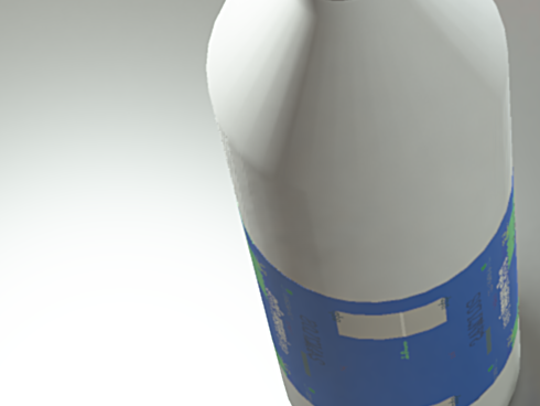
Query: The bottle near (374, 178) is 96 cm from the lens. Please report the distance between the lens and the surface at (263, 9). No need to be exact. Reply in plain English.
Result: The range from the camera to the surface at (263, 9) is 95 cm.
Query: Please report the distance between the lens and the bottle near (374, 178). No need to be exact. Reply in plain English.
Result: In camera coordinates, the bottle near (374, 178) has a depth of 96 cm.
